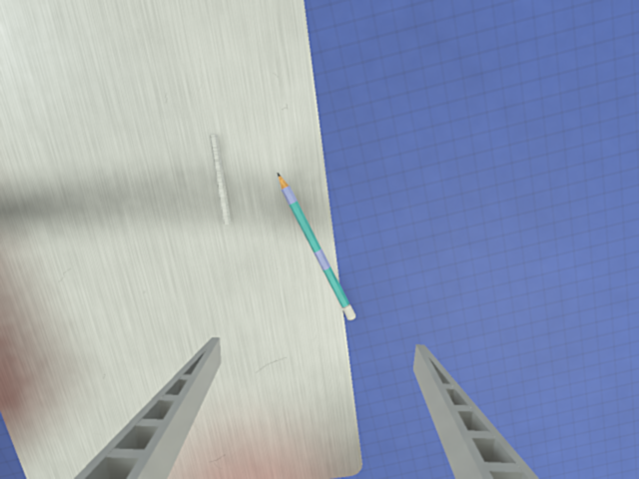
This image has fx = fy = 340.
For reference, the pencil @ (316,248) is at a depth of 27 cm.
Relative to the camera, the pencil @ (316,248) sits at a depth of 27 cm.
